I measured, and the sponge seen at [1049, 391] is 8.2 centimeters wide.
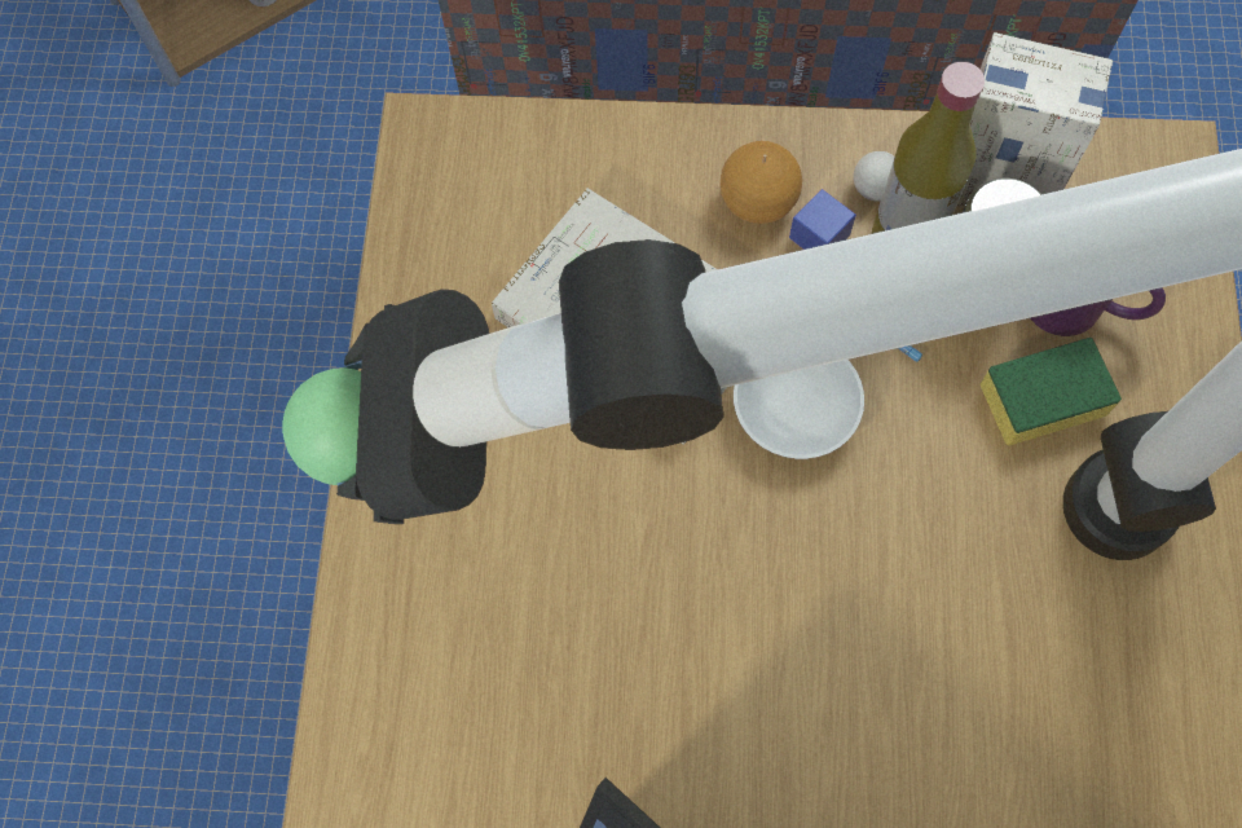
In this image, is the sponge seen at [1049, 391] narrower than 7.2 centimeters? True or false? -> False.
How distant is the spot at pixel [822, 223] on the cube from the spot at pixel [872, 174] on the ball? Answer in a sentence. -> Measured point to point, the spot at pixel [872, 174] on the ball and the spot at pixel [822, 223] on the cube are 8.2 centimeters apart.
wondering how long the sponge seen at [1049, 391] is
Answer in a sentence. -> The true length of the sponge seen at [1049, 391], not its pixel size, is 12.3 centimeters.
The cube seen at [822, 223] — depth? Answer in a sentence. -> The cube seen at [822, 223] has a depth from the camera of 143.1 centimeters.
